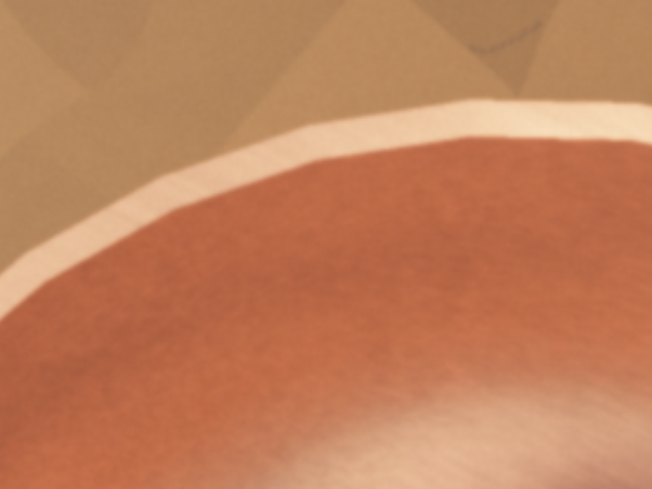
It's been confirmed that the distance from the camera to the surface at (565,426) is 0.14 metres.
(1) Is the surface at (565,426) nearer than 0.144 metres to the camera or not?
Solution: Yes.
